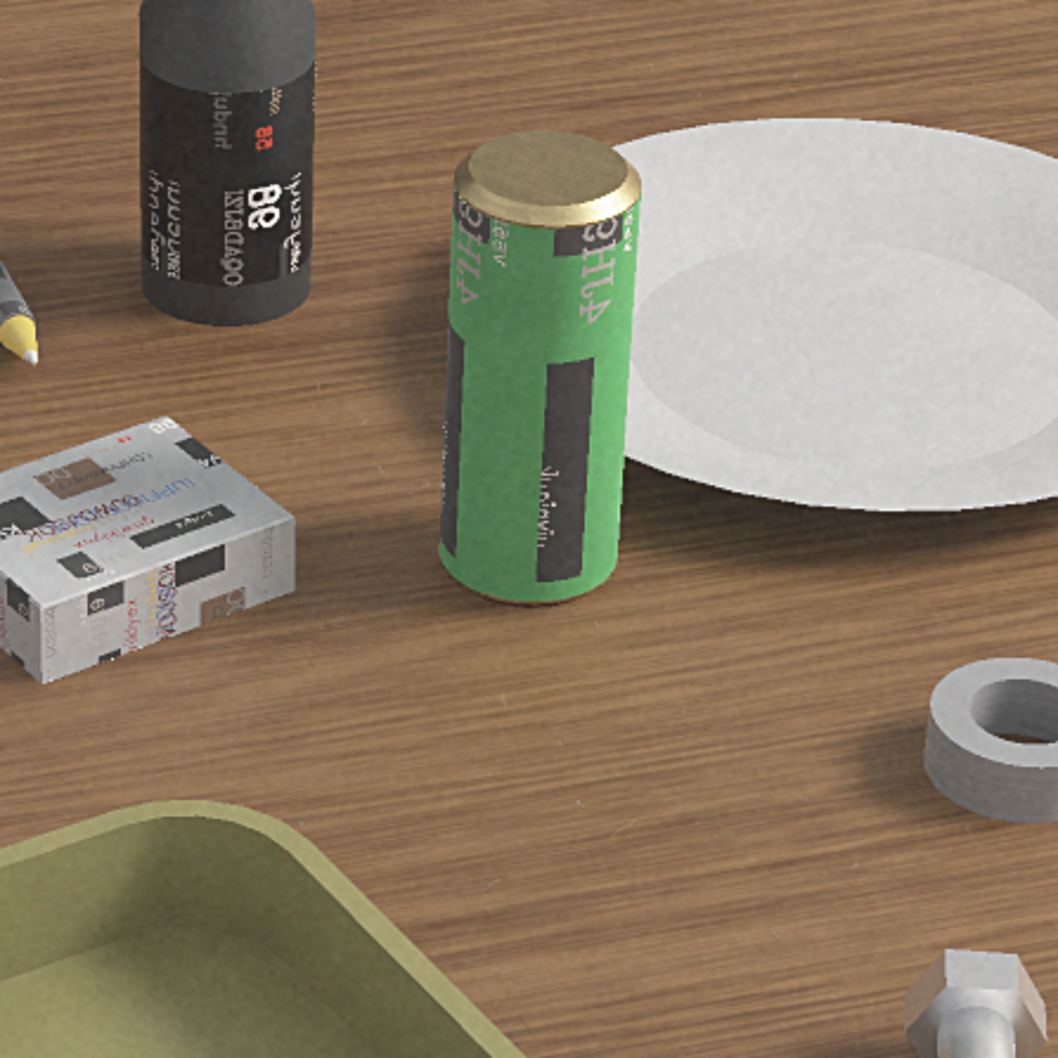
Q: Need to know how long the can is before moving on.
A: 0.14 metres.
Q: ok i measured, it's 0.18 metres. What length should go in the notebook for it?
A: 0.18 metres.
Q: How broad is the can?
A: 0.07 metres.
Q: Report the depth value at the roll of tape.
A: 1.56 metres.
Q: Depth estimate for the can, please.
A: 1.61 metres.
